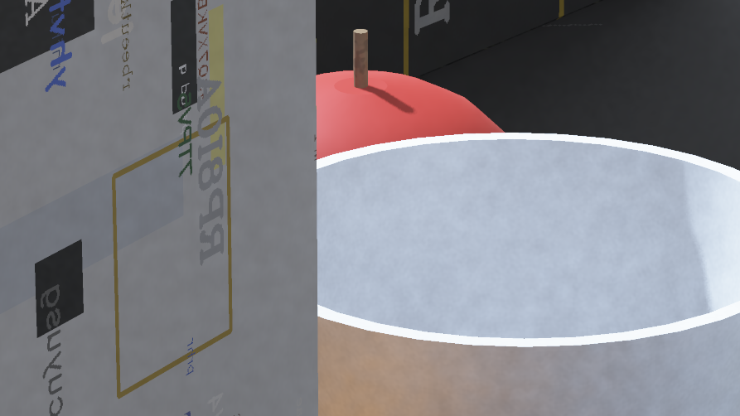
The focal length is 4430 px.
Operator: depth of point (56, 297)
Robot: It's 46 cm away.
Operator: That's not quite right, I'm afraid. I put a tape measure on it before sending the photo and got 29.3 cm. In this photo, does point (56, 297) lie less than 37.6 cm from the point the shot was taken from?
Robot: yes
